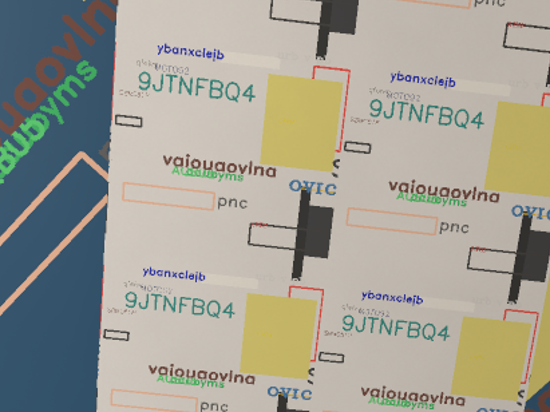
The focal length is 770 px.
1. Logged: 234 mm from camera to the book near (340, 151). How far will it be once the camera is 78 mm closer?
156 mm
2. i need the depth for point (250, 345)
251 mm
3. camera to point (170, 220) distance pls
243 mm
